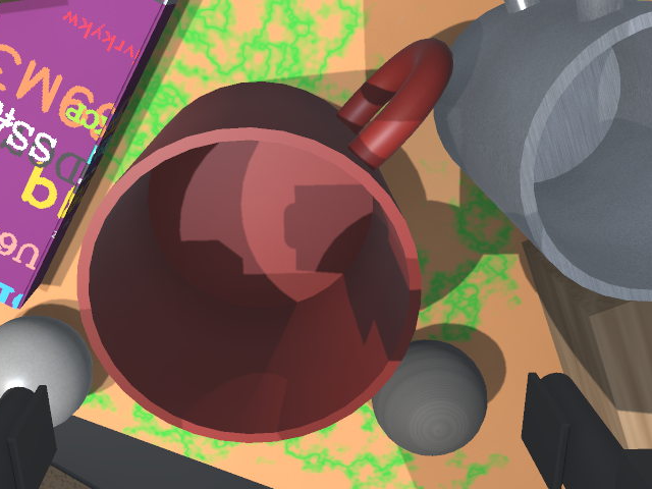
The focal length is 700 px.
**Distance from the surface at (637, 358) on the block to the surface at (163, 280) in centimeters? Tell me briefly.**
Approximately 15.5 centimetres.

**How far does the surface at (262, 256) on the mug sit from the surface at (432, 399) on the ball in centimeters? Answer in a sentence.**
The distance is about 8 centimetres.

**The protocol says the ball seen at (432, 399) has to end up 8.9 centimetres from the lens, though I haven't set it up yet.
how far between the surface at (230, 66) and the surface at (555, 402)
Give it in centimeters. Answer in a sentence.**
It comes to 16.2 centimetres.

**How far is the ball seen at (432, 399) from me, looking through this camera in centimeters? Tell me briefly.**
Around 24.5 centimetres.

